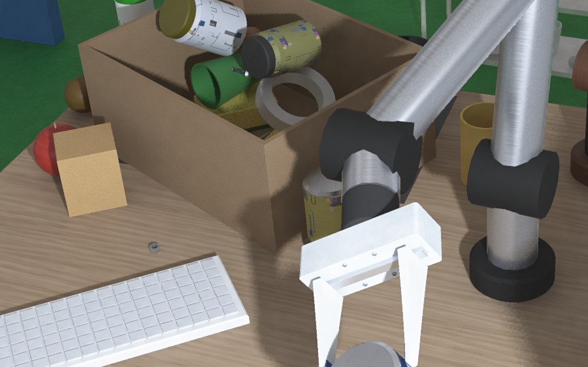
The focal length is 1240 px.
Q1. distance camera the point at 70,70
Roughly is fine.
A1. 3.9 meters

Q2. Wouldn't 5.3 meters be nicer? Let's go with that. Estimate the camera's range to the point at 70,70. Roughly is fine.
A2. 3.9 meters

